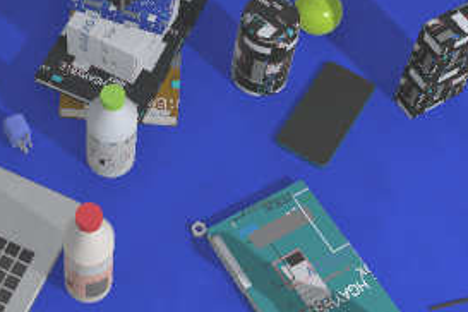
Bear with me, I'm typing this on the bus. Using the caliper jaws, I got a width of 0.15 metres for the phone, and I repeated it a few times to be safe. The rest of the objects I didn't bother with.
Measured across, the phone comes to 0.15 metres.
